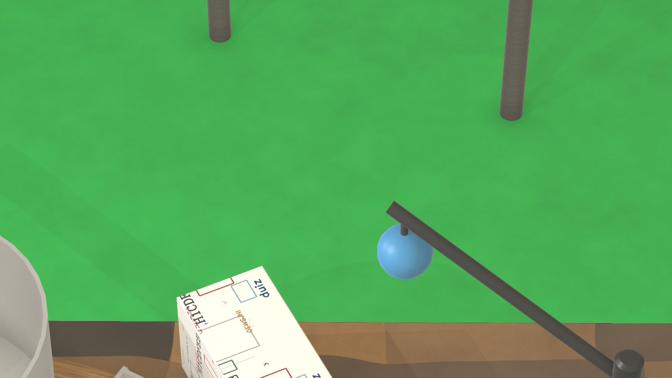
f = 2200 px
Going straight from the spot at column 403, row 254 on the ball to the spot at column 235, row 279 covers 19.9 inches.
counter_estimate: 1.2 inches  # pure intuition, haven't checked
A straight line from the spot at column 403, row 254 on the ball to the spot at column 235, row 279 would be 19.9 inches long.
